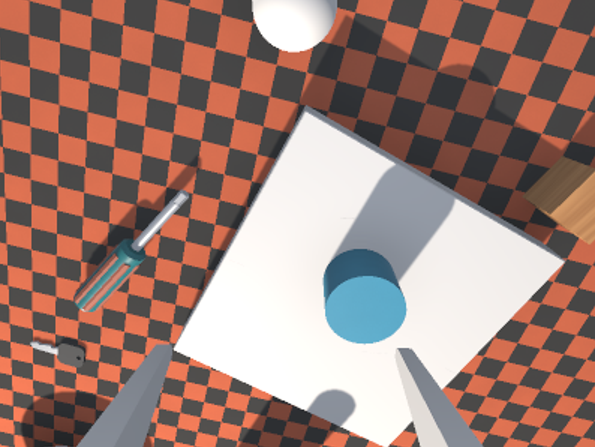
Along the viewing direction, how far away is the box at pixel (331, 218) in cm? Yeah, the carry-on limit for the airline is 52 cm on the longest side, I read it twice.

26.4

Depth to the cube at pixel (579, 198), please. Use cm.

25

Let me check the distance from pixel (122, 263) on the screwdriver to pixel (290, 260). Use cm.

12.8

